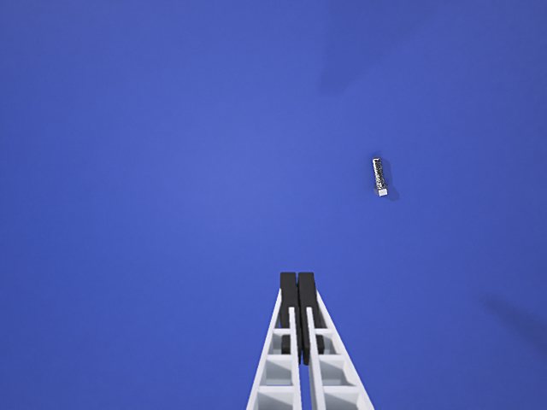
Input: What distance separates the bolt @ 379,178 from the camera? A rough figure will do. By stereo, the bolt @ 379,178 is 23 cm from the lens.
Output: Based on your figure, 23 cm.
